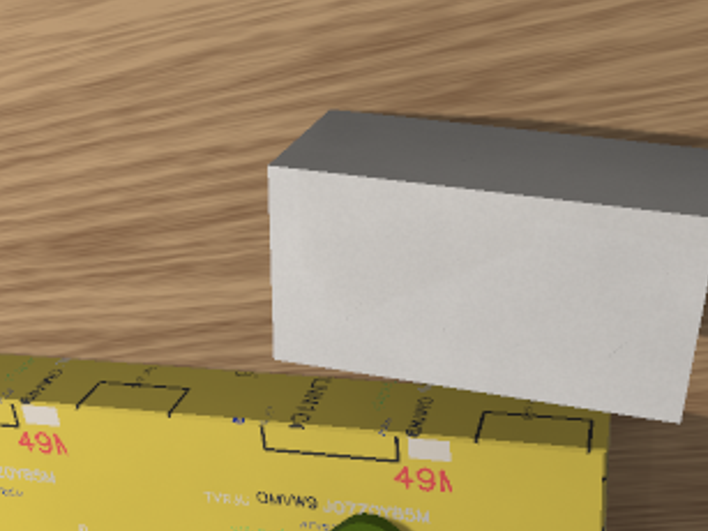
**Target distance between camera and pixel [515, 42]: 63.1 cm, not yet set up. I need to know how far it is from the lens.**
The distance between the lens and pixel [515, 42] is 19.4 cm.

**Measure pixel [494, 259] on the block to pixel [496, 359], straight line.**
As the crow flies, pixel [494, 259] on the block to pixel [496, 359] is 2.1 cm.

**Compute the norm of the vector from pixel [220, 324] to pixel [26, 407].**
Taking depth into account, pixel [220, 324] and pixel [26, 407] are 5.3 cm apart.

